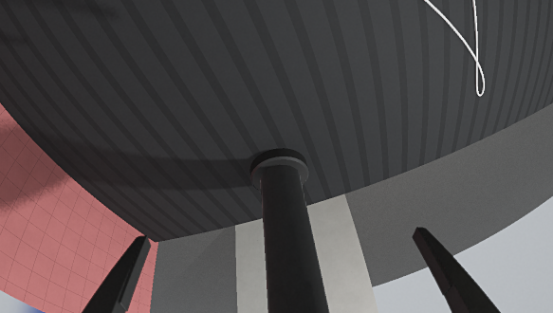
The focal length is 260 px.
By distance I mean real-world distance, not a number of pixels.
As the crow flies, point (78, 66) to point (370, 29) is 36 cm.
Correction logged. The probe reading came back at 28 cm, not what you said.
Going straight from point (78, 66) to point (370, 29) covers 28 cm.
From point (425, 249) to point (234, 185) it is 29 cm.
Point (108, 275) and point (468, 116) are 41 cm apart.
